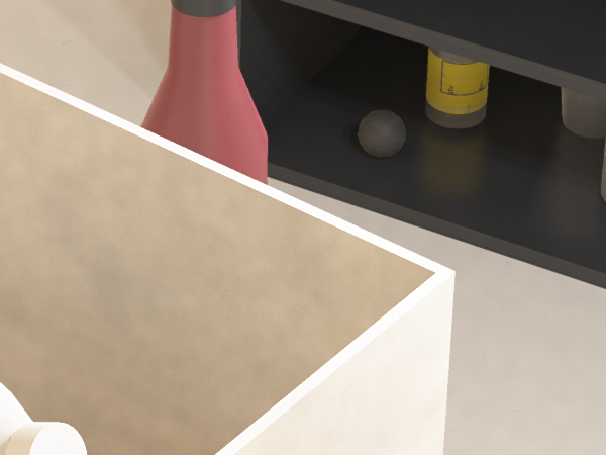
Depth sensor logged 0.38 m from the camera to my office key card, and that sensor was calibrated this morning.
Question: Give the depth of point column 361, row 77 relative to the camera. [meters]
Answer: I'd say 2.88 m.

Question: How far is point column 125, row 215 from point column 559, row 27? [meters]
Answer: That's roughly 1.26 m.

